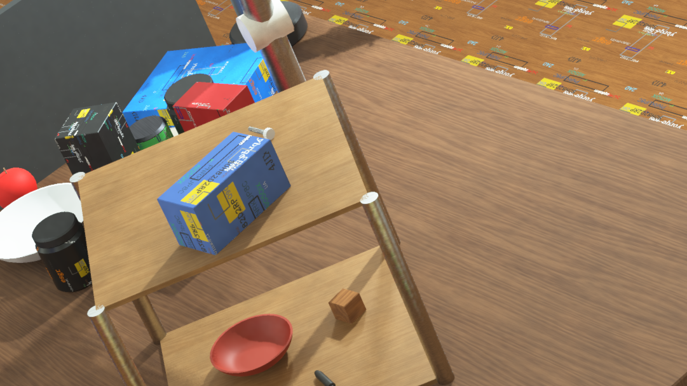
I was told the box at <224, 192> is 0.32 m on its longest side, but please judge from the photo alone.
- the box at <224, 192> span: 0.15 m
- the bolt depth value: 2.46 m
